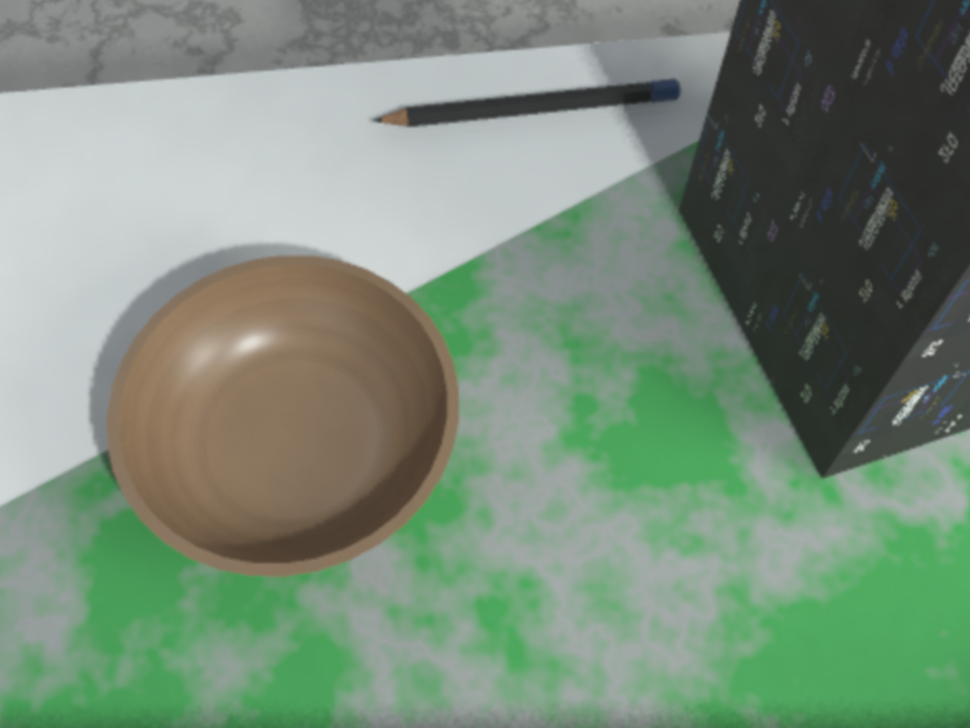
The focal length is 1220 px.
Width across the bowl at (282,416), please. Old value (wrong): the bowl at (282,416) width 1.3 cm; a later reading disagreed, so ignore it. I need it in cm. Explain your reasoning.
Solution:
Depth ≈ 30.2 cm
Edges: (107, 415), (457, 415)
Apparent span = 457 - 107 = 350 px
Real span = depth * apparent span / focal length = 30.2 * 350 / 1220 = 8.7 cm
